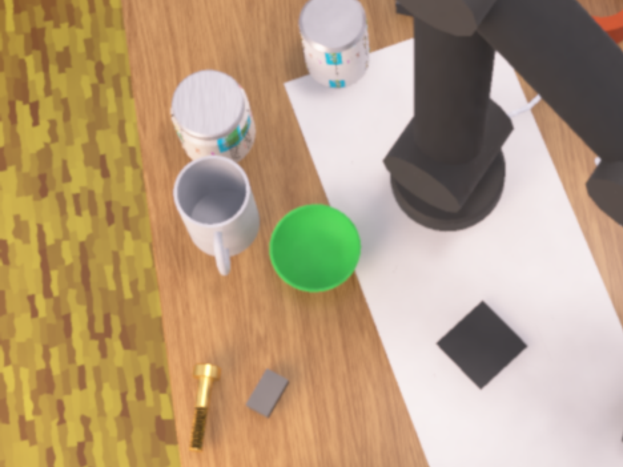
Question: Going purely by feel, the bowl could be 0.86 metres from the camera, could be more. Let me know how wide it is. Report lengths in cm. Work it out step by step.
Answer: Depth ≈ 187.0 cm
Edge pixels: (283, 279), (346, 216)
Size in the image = √((346 − 283)² + (279 − 216)²) = 89 px
Focal length ≈ 1690 px
Actual size = depth × size in the image ÷ focal length = 187.0 × 89 ÷ 1690 = 9.8 cm
